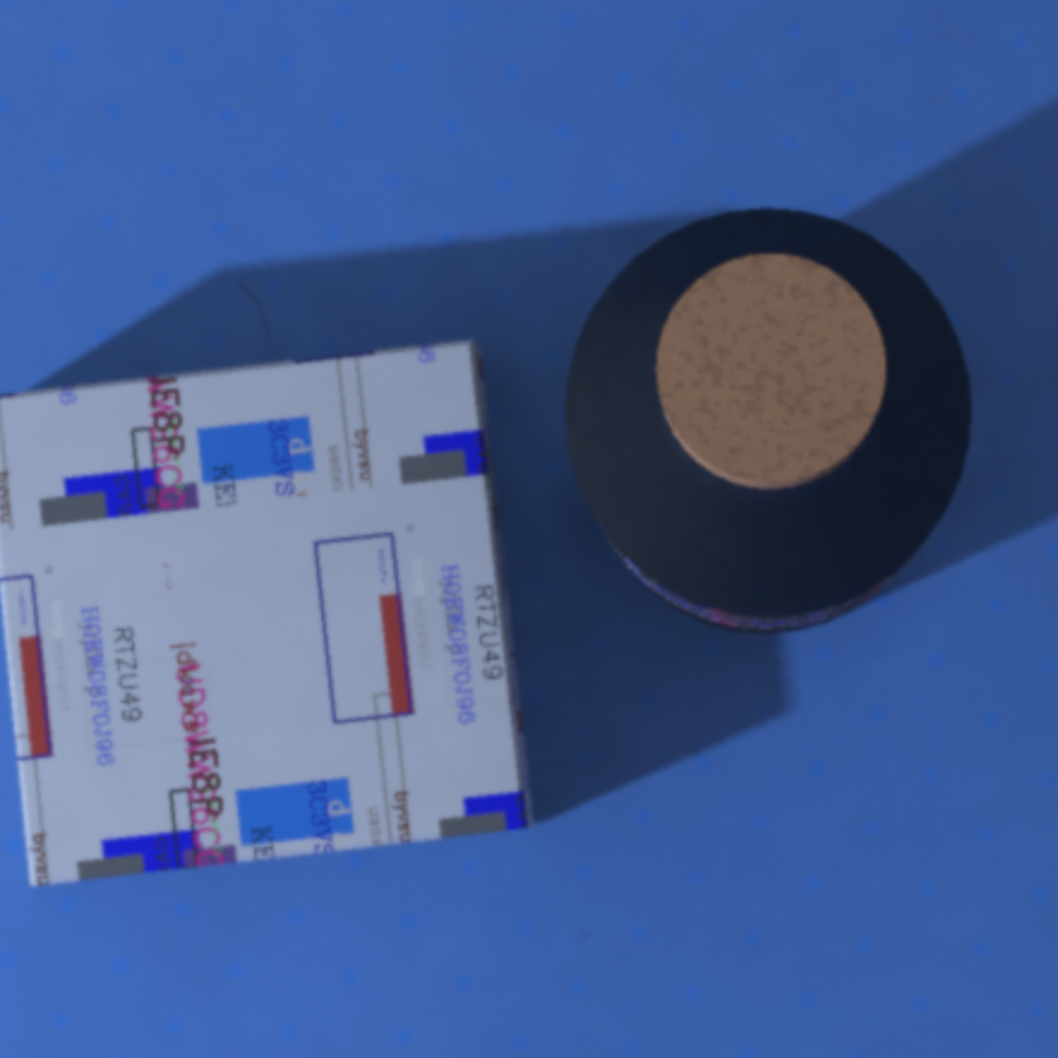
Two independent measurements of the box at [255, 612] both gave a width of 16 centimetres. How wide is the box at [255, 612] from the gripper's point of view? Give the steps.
True size: about 16.0 cm (your figure)
So the width is 16.0 cm.
